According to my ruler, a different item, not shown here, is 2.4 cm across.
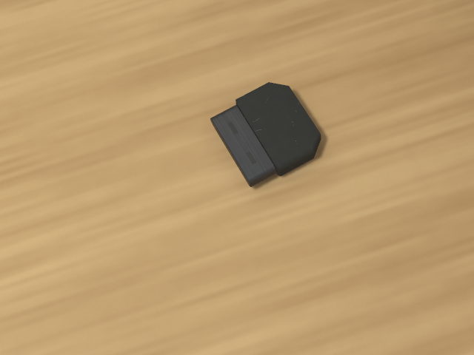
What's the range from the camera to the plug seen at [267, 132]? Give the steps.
Actual size: about 3.3 cm
Edges: (230, 155), (304, 111)
Size in pixels = sqrt((304 - 230)^2 + (155 - 111)^2) = 86 px
Focal length: about 750 px
Depth = focal length * actual size / size in pixels = 750 * 3.3 / 86 = 28.8 cm
